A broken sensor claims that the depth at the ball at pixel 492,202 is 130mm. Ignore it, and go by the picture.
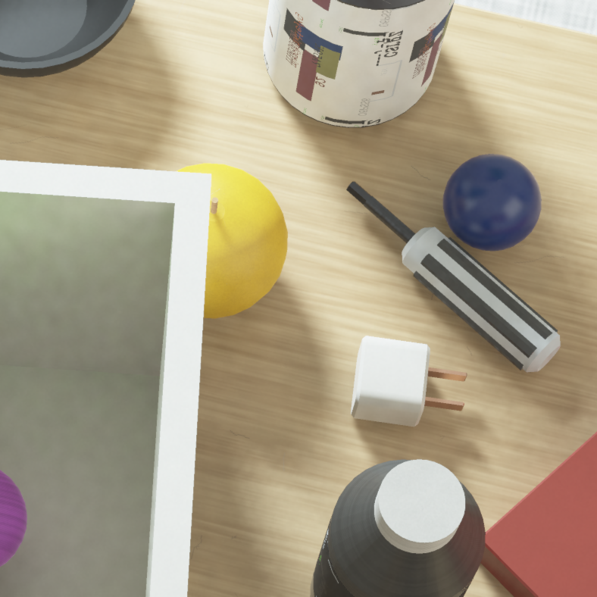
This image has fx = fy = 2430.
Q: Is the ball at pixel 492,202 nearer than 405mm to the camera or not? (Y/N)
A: N
